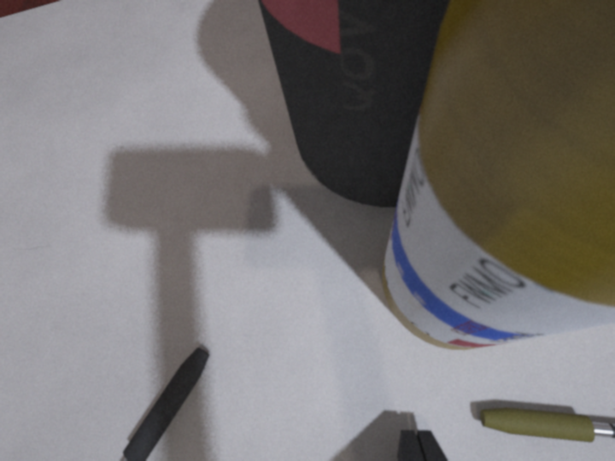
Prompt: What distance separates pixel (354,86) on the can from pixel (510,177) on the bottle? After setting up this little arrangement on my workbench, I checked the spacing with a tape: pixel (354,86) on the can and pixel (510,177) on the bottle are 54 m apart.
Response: About 54 mm, going by the photo. Is 54 m a typo?

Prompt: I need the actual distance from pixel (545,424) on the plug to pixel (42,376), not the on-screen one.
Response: approx 162 mm

